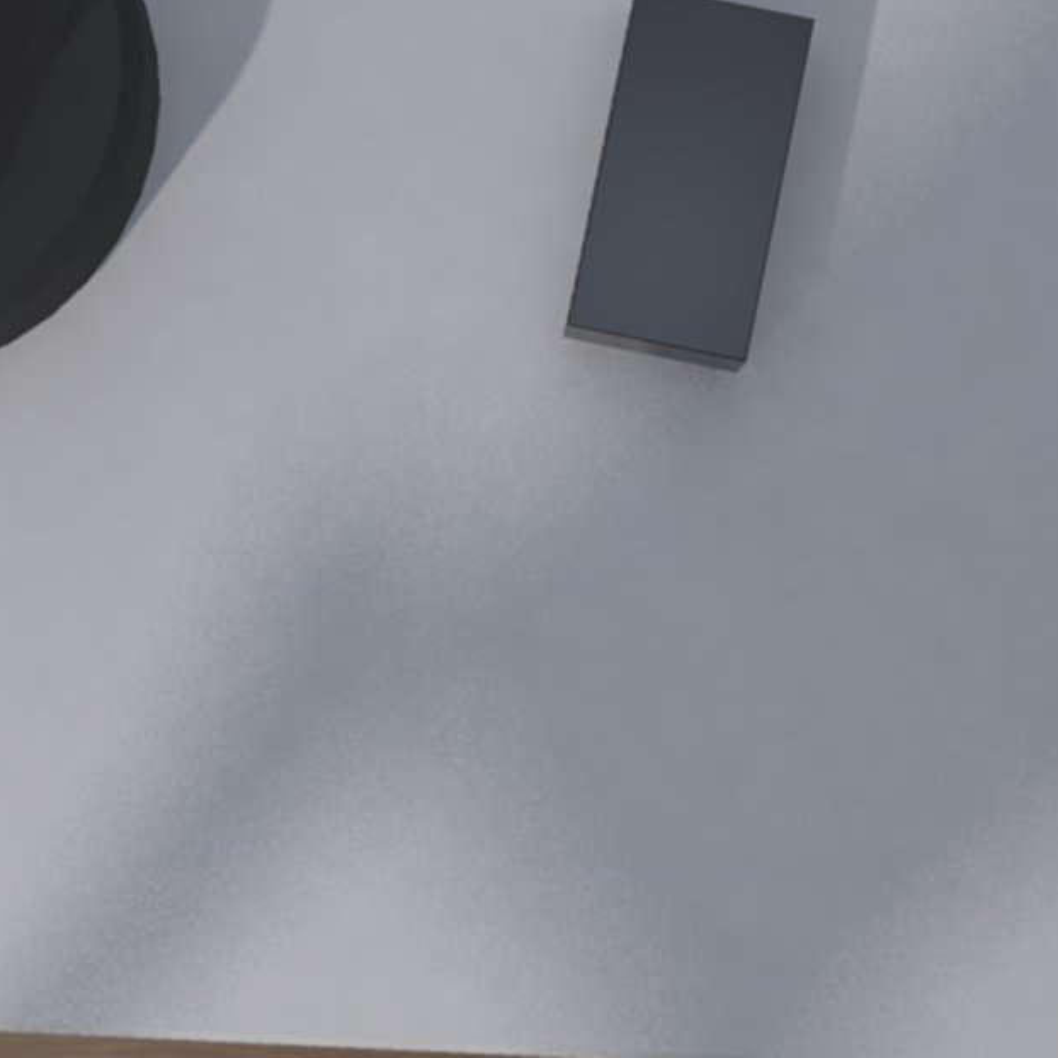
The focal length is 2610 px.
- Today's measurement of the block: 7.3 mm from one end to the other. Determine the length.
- I think there's been a mix-up: it looks like 7.3 centimetres, not 7.3 mm.
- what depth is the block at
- 52.1 centimetres
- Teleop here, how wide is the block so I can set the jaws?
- 3.7 centimetres
